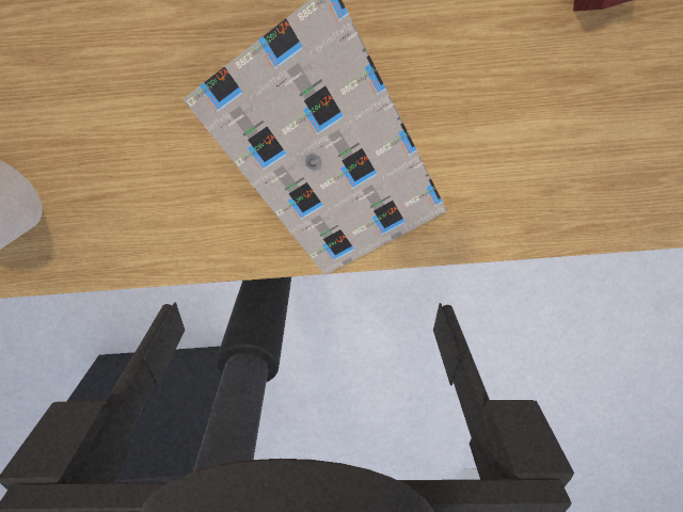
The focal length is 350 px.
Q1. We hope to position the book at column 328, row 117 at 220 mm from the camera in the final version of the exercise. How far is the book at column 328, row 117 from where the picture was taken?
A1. I'd say 312 mm.

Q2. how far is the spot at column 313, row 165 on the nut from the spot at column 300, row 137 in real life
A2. Somewhere around 28 mm.

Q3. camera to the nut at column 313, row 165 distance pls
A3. Approximately 332 mm.

